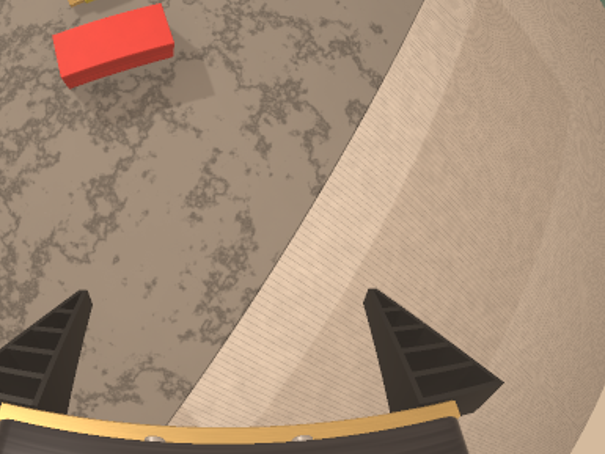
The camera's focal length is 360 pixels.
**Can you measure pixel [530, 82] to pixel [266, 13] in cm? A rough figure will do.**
~222 cm

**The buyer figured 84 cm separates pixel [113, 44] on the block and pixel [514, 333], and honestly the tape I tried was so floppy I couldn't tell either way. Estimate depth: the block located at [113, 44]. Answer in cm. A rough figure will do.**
~19 cm

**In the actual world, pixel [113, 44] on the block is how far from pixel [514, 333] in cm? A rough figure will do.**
~219 cm

